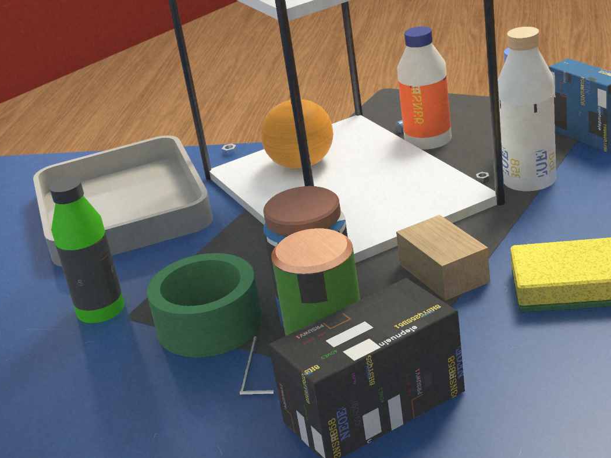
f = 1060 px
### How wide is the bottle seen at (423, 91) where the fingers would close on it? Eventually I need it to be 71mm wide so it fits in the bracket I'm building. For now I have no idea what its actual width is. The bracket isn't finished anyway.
53mm

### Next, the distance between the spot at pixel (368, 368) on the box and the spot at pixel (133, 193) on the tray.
540mm

